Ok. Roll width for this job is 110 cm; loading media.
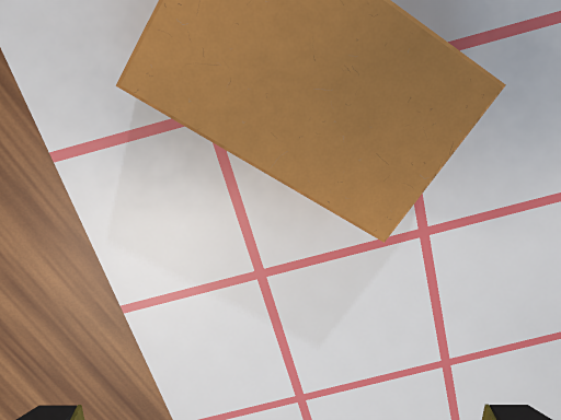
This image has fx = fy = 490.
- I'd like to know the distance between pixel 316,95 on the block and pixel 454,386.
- around 13 cm
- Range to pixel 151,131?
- around 14 cm
